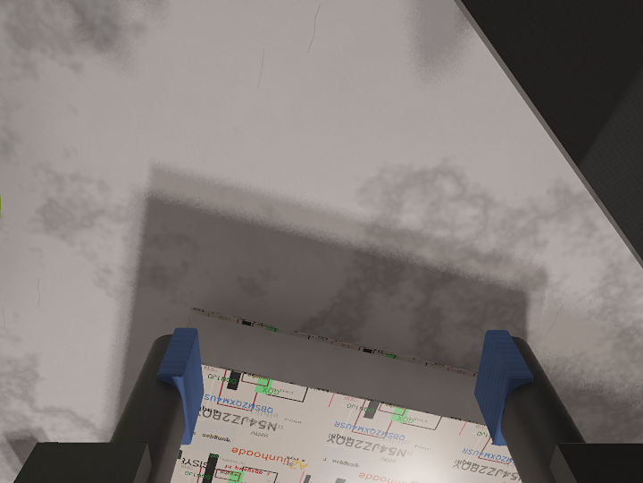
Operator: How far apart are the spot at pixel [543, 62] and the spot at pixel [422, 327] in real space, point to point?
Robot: 98.8 centimeters
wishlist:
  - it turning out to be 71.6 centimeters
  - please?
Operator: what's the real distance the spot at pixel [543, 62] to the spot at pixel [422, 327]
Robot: 98.8 centimeters
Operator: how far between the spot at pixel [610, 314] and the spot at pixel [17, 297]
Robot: 24.7 centimeters
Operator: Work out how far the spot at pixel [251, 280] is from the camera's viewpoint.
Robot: 21.4 centimeters
